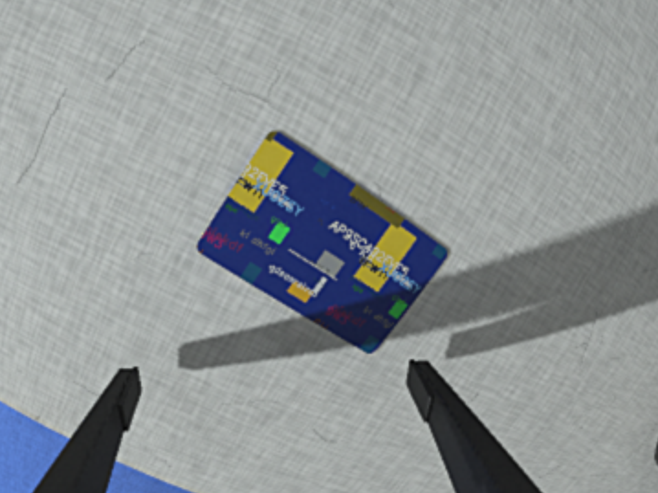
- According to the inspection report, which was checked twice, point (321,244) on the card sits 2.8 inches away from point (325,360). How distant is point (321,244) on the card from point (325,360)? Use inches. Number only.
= 2.8
